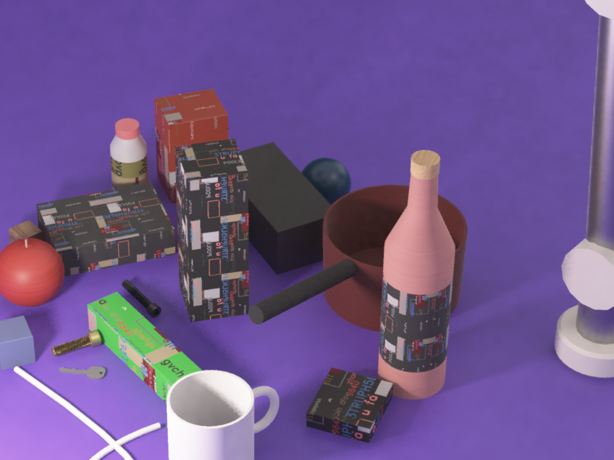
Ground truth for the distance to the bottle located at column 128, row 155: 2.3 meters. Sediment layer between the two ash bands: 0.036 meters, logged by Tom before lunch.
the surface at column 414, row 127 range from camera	2.5 meters
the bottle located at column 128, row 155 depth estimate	2.3 meters
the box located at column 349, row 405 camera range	2 meters
